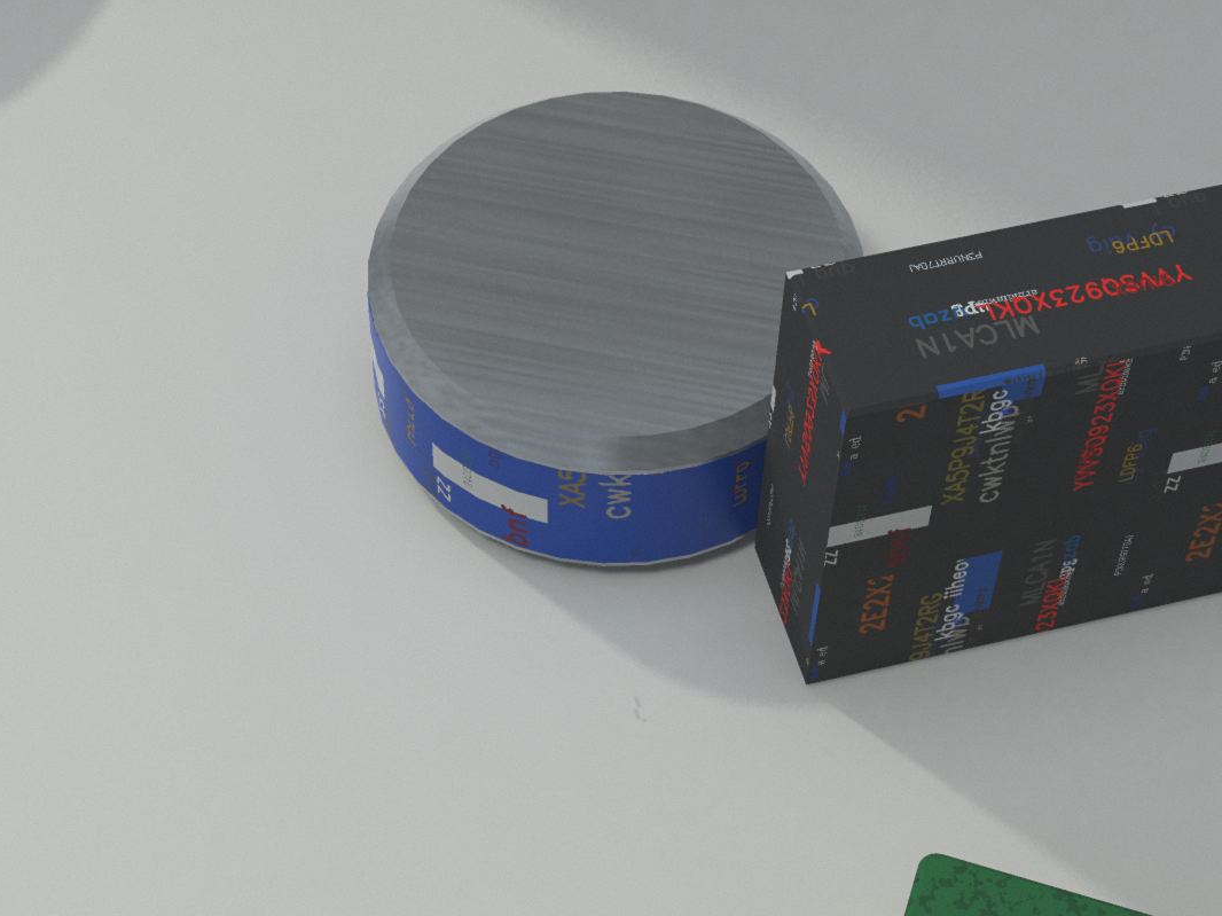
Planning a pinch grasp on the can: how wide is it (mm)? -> Somewhere near 75mm.
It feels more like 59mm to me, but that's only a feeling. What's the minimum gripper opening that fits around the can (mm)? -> The can: about 75mm.
